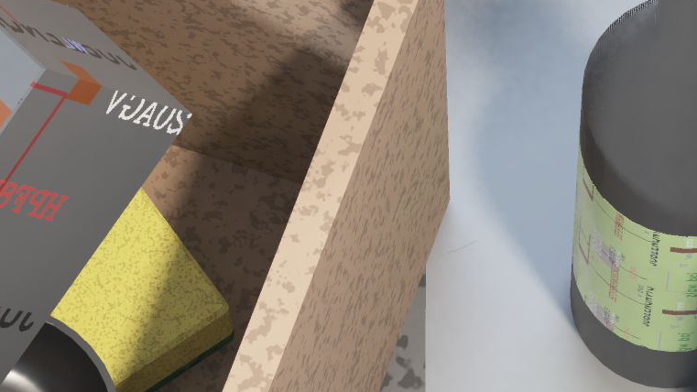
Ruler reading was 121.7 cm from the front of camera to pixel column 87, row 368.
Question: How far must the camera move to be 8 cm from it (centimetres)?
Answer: 113.7 cm

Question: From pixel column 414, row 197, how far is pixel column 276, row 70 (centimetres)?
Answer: 6.9 cm

